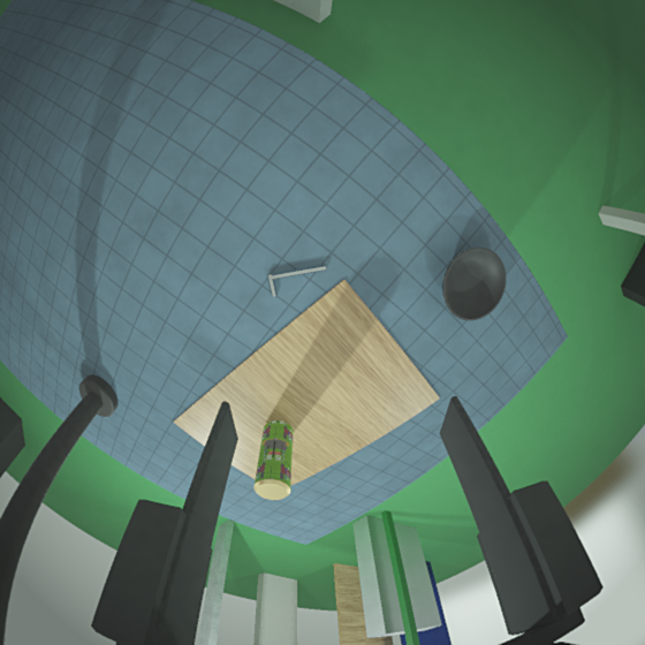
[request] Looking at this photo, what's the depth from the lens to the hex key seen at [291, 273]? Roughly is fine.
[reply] ~15 inches
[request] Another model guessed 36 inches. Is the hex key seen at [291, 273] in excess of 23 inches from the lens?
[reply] no
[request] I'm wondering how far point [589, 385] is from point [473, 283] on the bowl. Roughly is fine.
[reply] ~82 inches
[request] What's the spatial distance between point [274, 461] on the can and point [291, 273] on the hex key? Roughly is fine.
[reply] ~11 inches
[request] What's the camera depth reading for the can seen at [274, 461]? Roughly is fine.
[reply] ~15 inches
